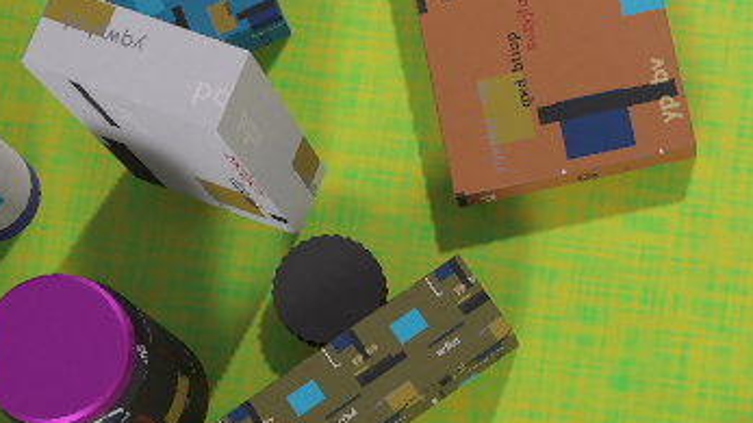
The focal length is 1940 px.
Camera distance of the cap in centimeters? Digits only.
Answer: 94
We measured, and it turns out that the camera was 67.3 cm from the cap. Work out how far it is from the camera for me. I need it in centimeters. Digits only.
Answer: 67.3
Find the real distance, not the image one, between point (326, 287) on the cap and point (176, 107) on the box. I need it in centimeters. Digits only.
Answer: 11.9
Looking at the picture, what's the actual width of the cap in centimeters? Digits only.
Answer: 3.8
